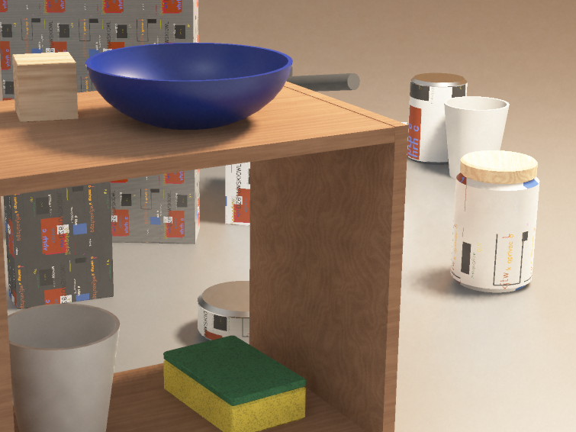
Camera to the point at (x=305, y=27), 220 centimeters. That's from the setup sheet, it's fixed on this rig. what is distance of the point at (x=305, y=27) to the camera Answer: 220 centimeters
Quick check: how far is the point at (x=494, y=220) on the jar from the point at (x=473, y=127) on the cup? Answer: around 31.1 centimeters
